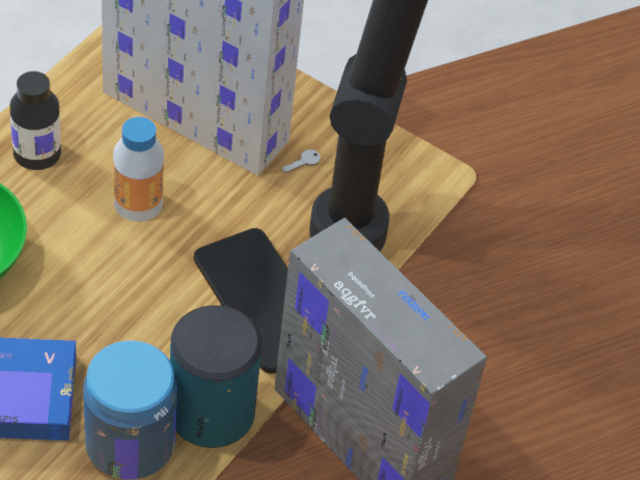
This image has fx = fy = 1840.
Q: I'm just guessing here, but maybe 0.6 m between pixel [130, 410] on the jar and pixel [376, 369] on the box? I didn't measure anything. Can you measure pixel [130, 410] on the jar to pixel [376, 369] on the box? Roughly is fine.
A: about 0.2 m
